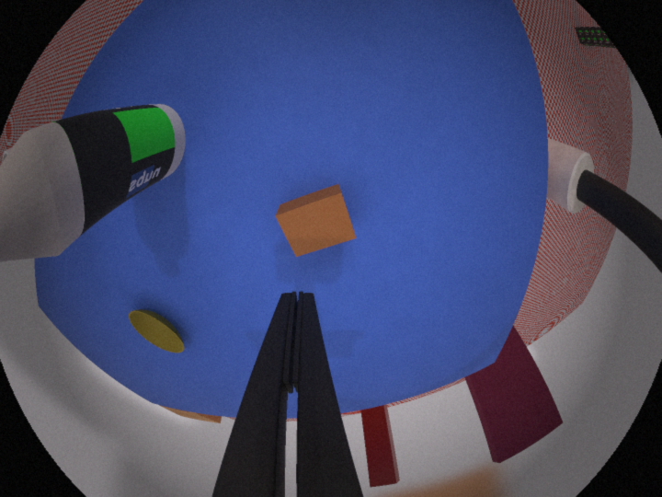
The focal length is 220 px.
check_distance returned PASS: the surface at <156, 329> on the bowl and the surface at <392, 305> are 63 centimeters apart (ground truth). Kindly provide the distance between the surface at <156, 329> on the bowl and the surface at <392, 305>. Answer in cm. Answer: It comes to 63 cm.
